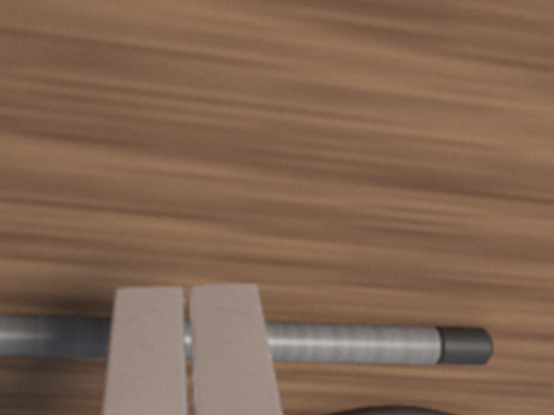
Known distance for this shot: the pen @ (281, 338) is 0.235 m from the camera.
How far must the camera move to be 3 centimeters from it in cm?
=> 20.5
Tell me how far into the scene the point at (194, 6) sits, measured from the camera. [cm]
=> 17.7
